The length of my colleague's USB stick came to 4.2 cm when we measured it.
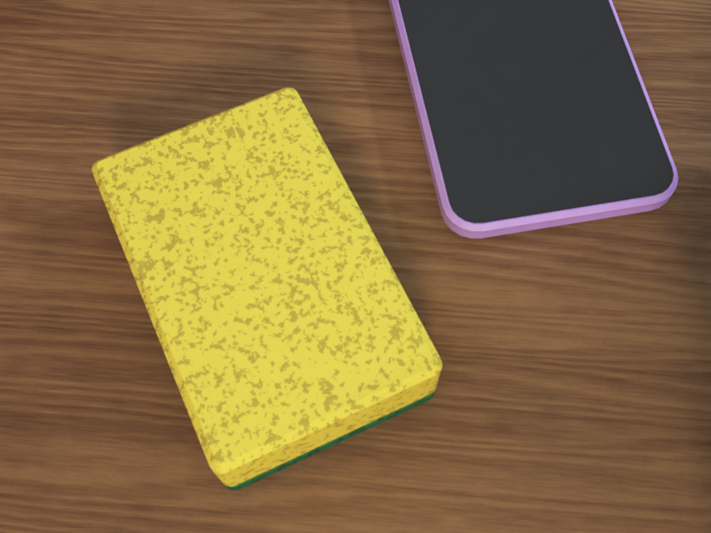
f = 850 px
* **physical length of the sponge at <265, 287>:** 10.2 cm
